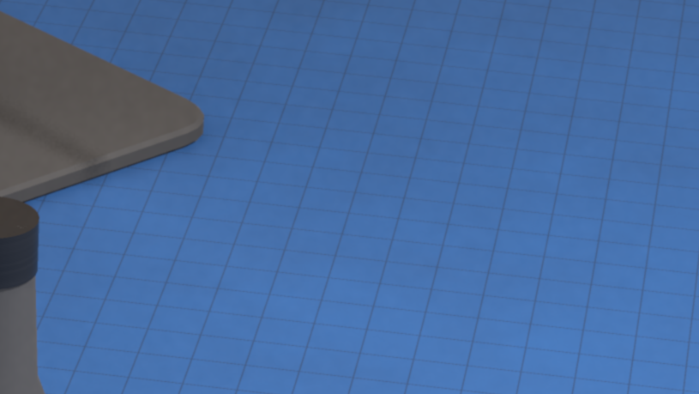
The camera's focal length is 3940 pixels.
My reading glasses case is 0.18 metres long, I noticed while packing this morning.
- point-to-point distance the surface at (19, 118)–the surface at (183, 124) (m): 0.07
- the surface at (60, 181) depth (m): 1.75
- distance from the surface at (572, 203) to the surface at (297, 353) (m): 0.2
